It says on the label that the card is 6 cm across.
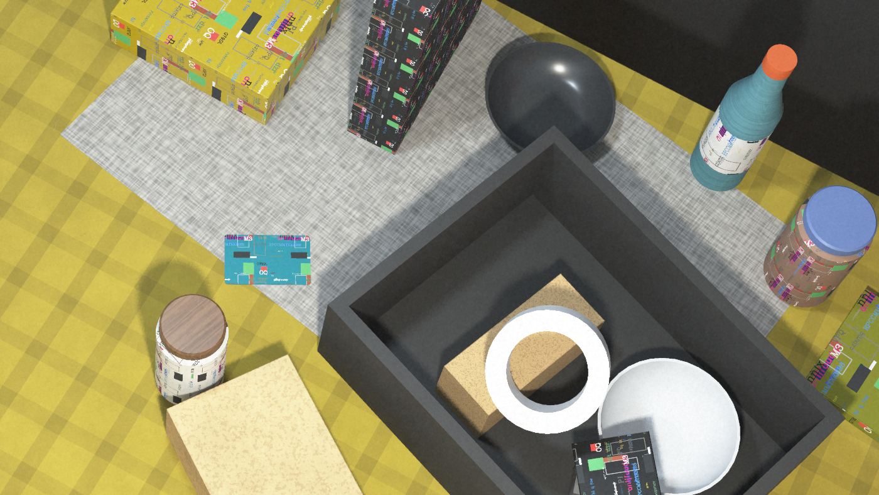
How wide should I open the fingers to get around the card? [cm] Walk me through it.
Actual size = 6.0 cm (as stated)
So the width is 6.0 cm.
